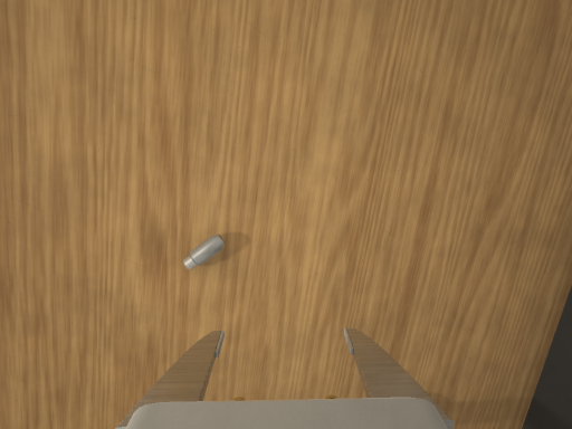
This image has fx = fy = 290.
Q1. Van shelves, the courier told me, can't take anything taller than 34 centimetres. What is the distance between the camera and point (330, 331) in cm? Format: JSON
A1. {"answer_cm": 42.4}

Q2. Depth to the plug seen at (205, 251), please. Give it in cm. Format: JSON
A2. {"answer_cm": 33.2}

